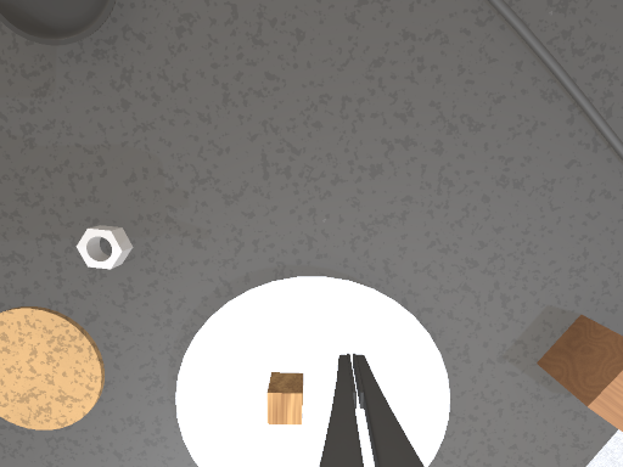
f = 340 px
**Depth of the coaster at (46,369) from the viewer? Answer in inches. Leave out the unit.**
9.6

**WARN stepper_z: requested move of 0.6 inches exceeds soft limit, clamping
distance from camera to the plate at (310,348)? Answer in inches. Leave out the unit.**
9.5

